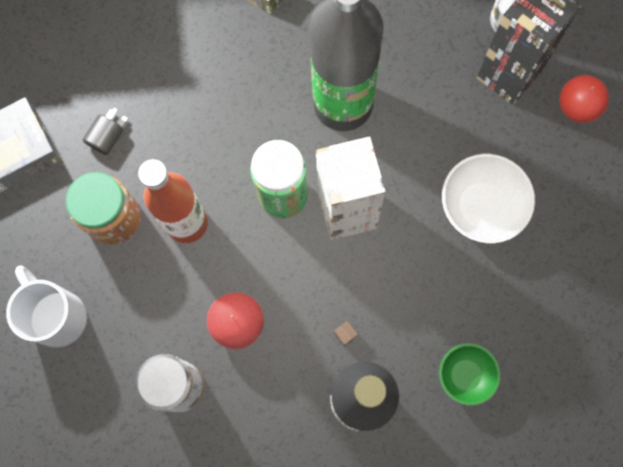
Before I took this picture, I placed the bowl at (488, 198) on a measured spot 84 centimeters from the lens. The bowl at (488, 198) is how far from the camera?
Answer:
84 centimeters
